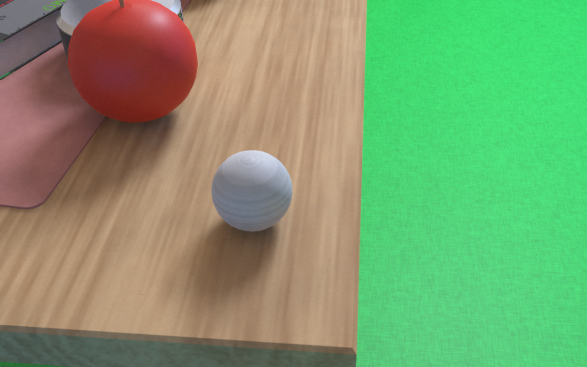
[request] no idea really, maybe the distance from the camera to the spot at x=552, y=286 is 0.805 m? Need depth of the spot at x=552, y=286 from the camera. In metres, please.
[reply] About 1.106 m.
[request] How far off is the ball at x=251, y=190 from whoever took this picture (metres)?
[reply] About 0.298 m.
